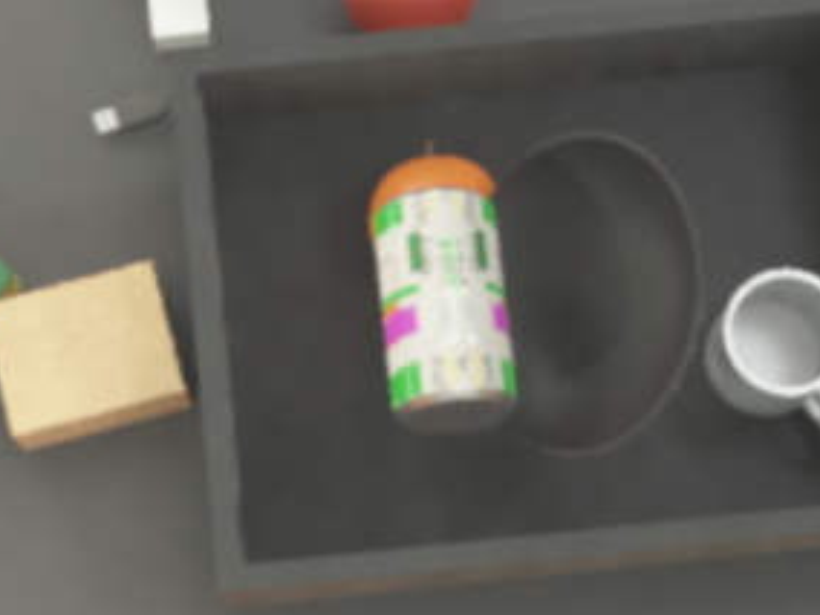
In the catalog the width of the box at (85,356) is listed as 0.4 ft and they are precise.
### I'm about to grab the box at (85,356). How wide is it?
0.4 ft, as you mentioned.

